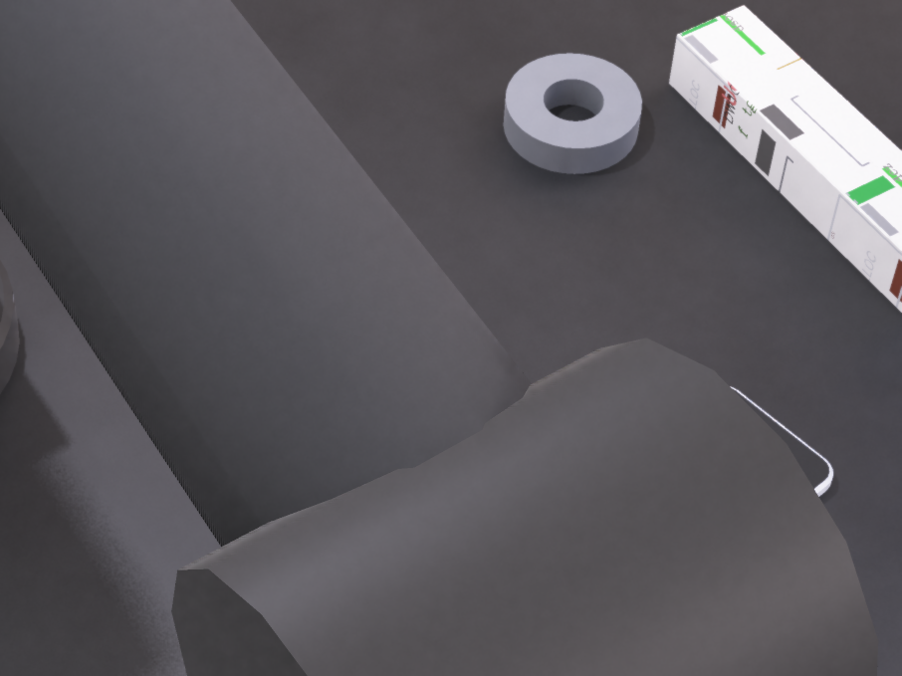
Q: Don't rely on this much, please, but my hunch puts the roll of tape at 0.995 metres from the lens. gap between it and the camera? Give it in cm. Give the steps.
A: Physical size ≈ 7.1 cm
Edge pixels: (504, 107), (639, 119)
Apparent size = √((639 - 504)² + (119 - 107)²) = 136 px
Focal length ≈ 2220 px
Depth = focal length · physical size / apparent size = 2220 · 7.1 / 136 = 115.9 cm
